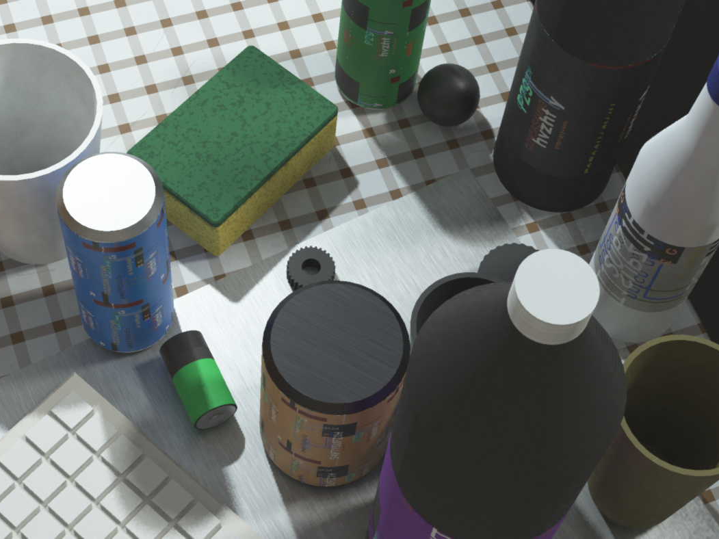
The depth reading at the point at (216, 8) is 926 mm.
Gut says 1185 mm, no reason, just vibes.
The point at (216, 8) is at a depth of 926 mm.
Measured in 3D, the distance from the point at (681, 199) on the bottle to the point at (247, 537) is 287 mm.
